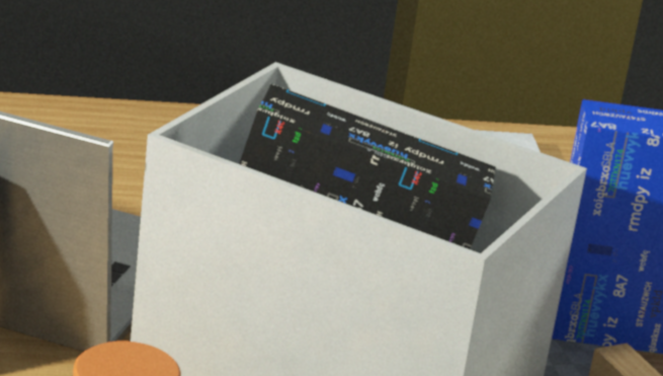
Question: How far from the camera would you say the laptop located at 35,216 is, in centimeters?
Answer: 152

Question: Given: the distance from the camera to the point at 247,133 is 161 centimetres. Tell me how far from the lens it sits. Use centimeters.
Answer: 161

